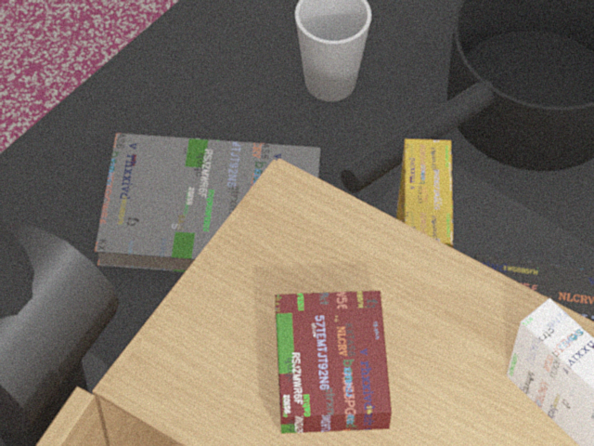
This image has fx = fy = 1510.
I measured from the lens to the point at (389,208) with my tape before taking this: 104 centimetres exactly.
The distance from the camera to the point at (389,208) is 104 centimetres.
